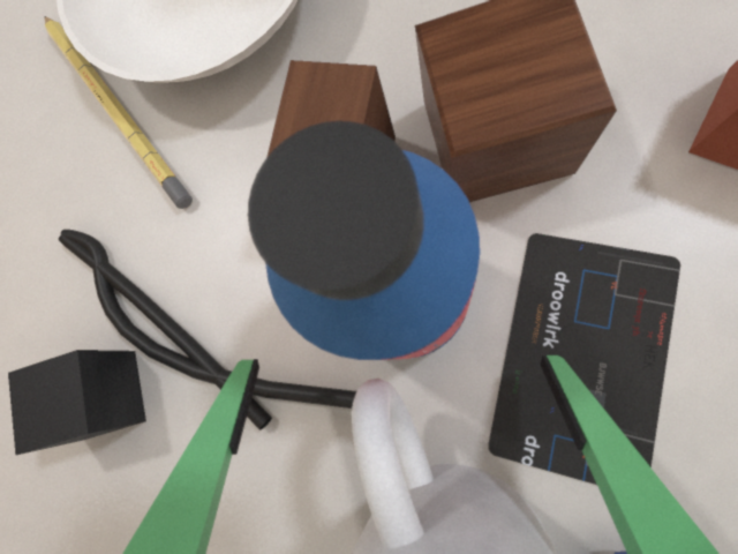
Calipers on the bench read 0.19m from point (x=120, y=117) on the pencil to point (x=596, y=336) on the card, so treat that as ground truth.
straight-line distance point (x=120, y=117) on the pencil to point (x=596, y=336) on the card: 0.19m.
